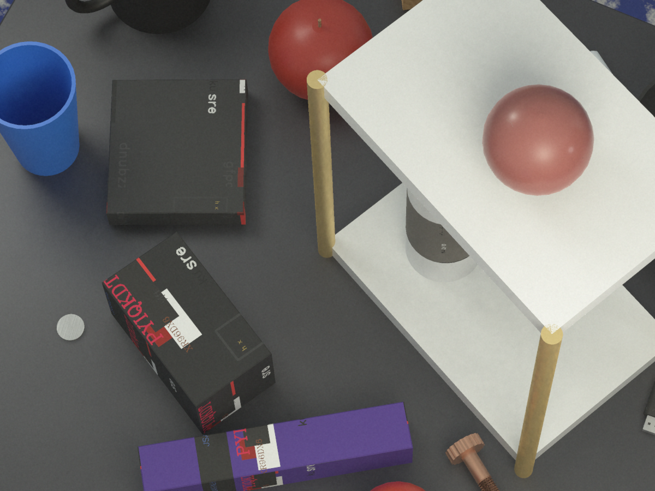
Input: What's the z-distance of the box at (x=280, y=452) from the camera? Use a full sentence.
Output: Along the camera's viewing axis, the box at (x=280, y=452) is 166 centimeters out.
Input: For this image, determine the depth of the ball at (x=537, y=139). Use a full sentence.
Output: Relative to the camera, the ball at (x=537, y=139) sits at a depth of 139 centimeters.
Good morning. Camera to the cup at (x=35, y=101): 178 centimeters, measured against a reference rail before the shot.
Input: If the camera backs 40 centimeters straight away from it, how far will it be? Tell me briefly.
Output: Going by the figure you gave, it's 218 centimeters.
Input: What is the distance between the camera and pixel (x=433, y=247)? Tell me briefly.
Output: The z-distance from the camera to pixel (x=433, y=247) is 167 centimeters.
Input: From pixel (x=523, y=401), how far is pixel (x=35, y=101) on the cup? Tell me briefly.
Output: Pixel (x=35, y=101) on the cup and pixel (x=523, y=401) are 45 centimeters apart.
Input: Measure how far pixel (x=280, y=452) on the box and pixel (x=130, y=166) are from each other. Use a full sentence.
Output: Measured in 3D, the distance from pixel (x=280, y=452) on the box to pixel (x=130, y=166) is 27 centimeters.
